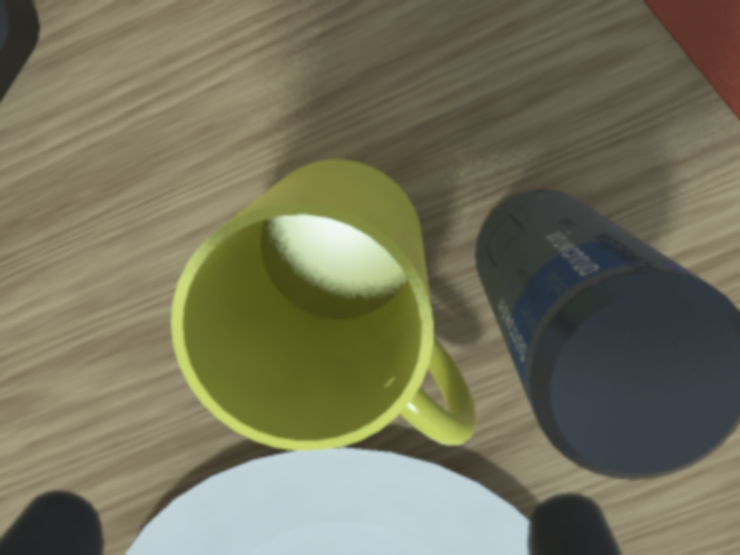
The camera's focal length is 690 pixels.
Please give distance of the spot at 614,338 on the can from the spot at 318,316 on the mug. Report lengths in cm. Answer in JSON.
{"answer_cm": 15.9}
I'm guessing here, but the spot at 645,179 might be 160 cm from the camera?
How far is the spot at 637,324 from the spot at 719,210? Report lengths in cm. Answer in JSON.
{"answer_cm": 15.5}
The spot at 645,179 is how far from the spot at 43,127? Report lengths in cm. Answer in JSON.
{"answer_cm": 24.3}
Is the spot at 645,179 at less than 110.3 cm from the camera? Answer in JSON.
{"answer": true}
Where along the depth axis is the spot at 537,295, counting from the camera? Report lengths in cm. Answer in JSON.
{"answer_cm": 17.4}
